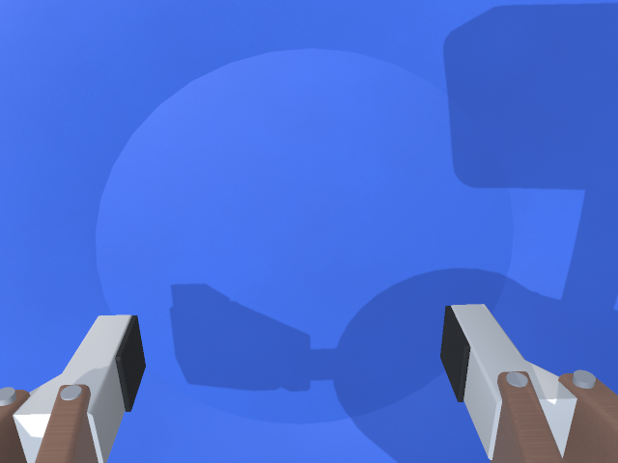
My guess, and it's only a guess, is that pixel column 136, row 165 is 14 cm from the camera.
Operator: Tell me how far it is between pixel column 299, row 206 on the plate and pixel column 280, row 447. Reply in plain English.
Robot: Approximately 10 cm.
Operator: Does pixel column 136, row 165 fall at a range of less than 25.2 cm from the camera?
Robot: Yes
